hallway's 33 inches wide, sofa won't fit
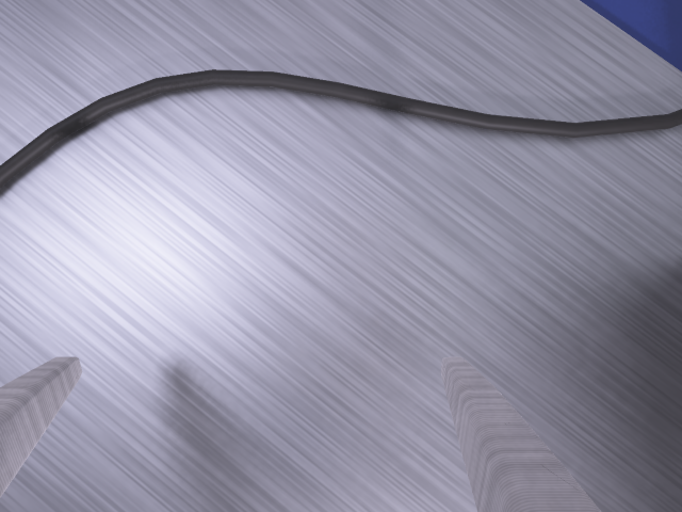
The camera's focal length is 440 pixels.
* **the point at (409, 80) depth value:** 4.5 inches.
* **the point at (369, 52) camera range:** 4.5 inches.
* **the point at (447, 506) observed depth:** 4 inches.
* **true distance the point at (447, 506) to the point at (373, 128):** 3.6 inches.
